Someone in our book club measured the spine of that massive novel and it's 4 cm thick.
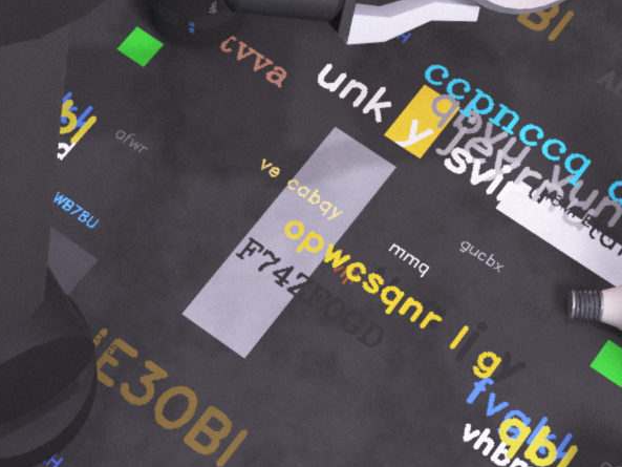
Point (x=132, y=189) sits 106 cm from the camera.
